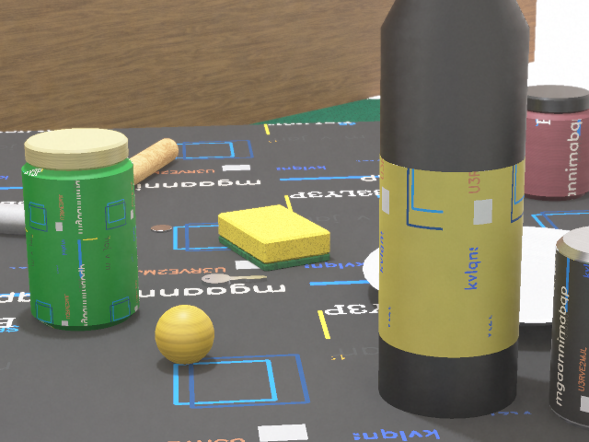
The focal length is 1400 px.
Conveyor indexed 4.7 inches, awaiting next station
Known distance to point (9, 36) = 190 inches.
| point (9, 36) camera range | 190 inches. |
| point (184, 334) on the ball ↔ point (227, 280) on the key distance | 7.9 inches. |
